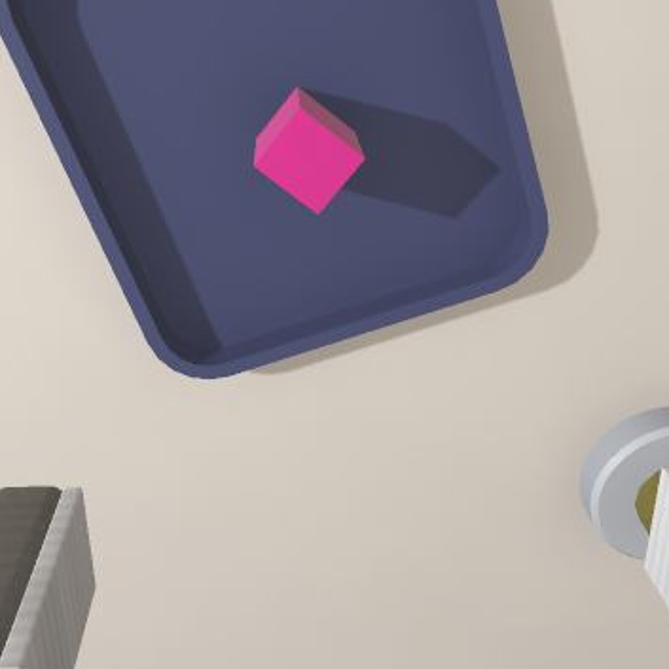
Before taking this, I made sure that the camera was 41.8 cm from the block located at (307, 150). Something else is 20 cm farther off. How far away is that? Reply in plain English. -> It works out to 61.8 cm.
